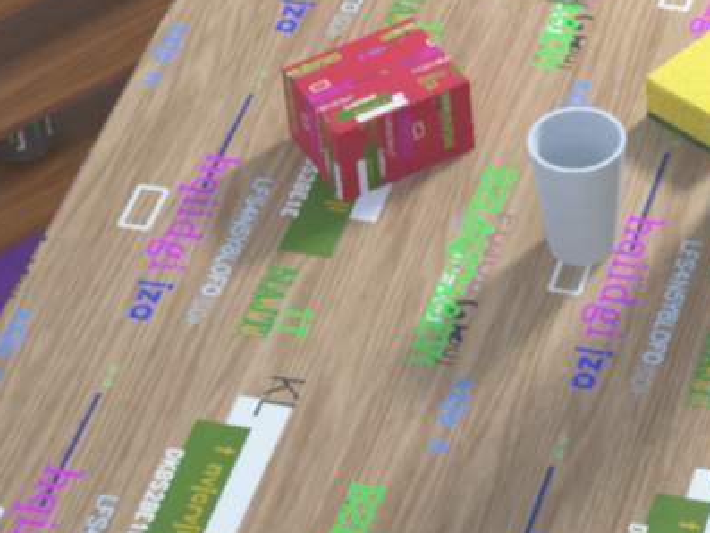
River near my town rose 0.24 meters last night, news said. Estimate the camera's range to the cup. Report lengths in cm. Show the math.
Real size ≈ 10.7 cm
Edges: (576, 108), (576, 265)
Apparent size = 265 − 108 = 157 px
Focal length ≈ 3550 px
Distance from the camera = focal length × real size / apparent size = 3550 × 10.7 / 157 = 241.9 cm
